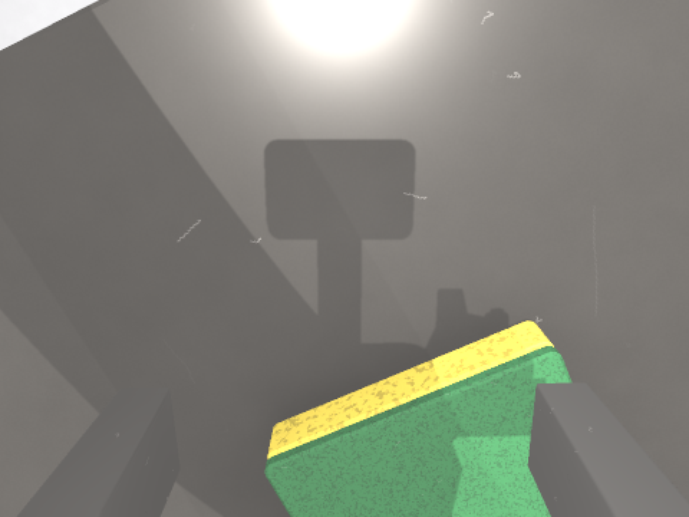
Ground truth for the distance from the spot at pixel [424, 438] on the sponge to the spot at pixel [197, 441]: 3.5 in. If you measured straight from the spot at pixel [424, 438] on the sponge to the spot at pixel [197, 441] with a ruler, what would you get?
3.5 in
